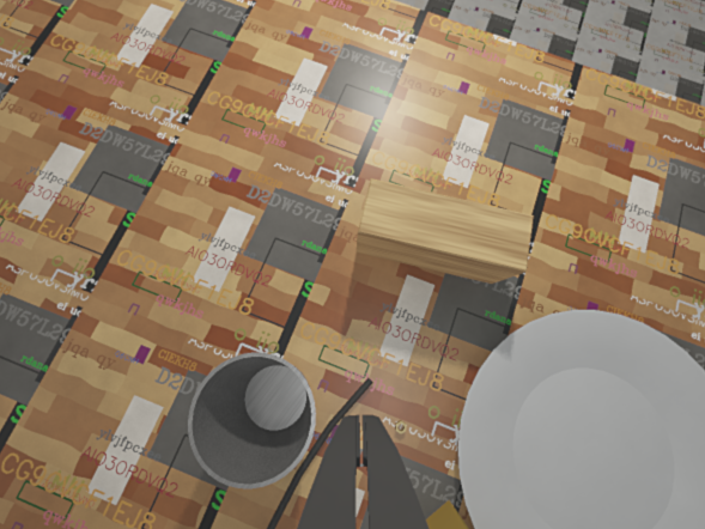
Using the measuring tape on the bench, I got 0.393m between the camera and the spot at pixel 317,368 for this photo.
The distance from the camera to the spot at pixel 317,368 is 0.393m.
